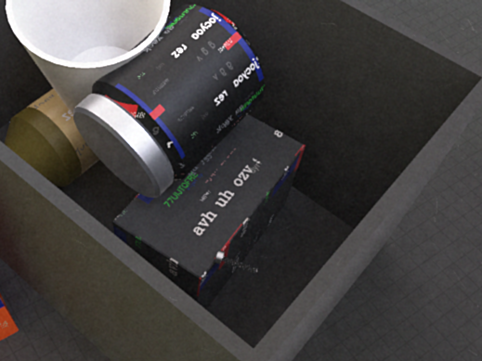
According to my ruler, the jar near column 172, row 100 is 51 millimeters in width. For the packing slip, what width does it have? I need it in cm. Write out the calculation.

True span = 5.1 cm (given)
No estimate is needed, so the answer is 5.1 cm.
